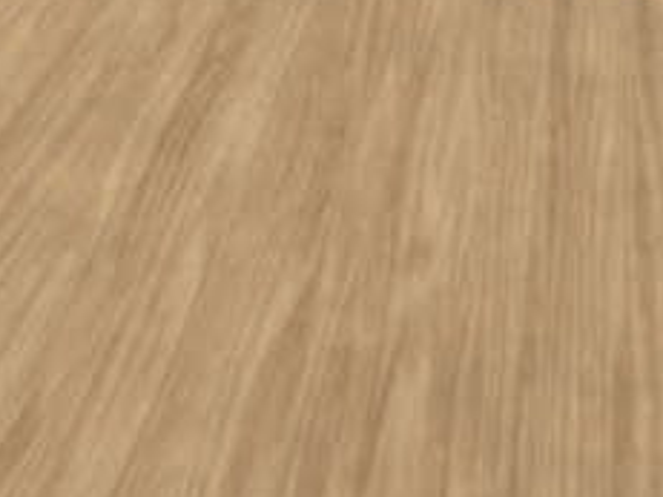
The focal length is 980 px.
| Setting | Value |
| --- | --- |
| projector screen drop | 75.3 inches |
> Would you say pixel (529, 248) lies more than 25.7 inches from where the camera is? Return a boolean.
false
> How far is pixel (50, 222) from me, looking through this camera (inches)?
roughly 15.9 inches
